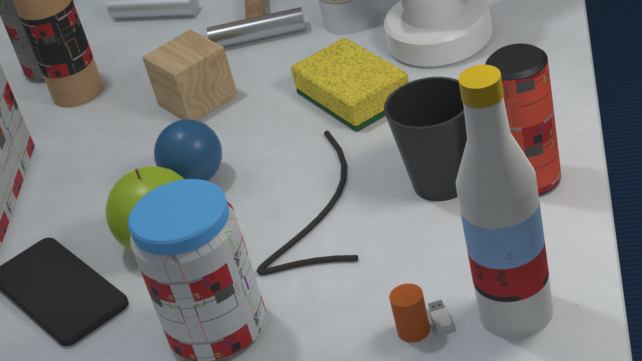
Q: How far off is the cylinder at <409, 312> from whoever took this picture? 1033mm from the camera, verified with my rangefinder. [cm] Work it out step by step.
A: Distance from the camera: about 103.3 cm (given)
There's nothing to calculate: the depth is 103.3 cm.
